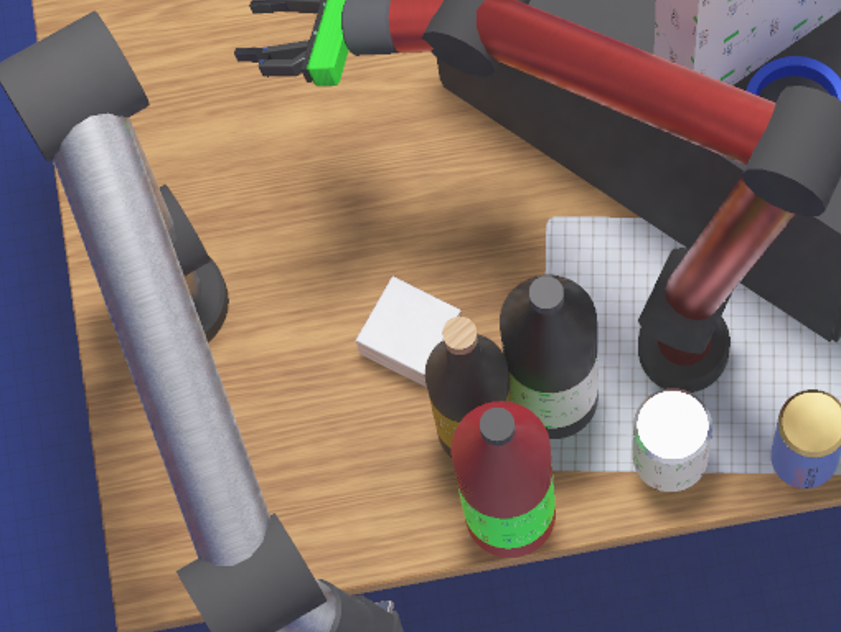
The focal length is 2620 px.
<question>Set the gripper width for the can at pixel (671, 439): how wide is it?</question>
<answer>about 0.07 m</answer>
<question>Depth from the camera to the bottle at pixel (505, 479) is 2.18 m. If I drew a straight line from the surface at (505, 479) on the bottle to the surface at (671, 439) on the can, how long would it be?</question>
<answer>about 0.21 m</answer>
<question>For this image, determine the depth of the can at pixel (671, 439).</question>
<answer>about 2.33 m</answer>
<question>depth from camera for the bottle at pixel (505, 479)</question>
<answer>2.18 m</answer>
